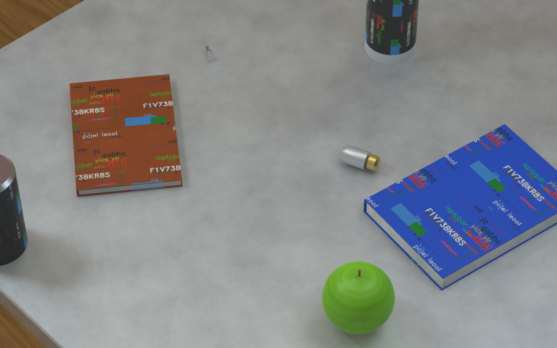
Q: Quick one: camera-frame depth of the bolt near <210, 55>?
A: Roughly 2.07 meters.
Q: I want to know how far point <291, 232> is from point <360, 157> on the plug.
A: 0.13 meters
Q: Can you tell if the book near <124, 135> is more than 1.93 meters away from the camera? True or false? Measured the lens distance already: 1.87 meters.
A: False.
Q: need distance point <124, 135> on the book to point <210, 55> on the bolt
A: 0.16 meters
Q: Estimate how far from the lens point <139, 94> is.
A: Depth: 1.91 meters.
